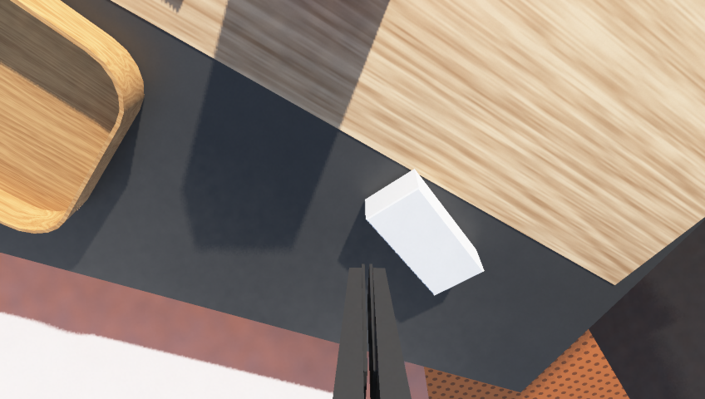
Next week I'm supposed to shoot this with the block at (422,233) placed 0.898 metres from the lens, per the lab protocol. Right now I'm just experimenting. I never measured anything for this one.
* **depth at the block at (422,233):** 0.285 metres
